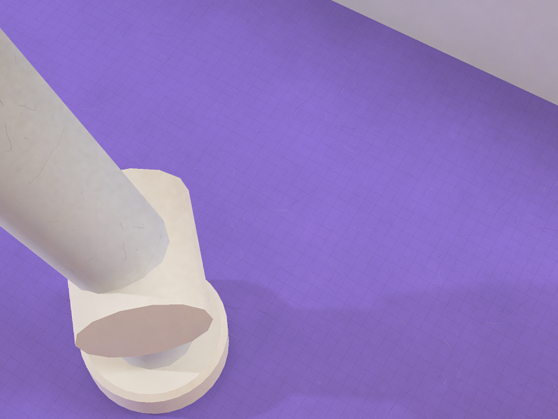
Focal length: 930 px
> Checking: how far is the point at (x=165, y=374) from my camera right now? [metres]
approximately 0.579 meters
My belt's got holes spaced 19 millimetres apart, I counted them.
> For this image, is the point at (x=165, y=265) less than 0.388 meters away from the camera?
no
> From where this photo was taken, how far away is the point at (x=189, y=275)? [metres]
approximately 0.479 meters
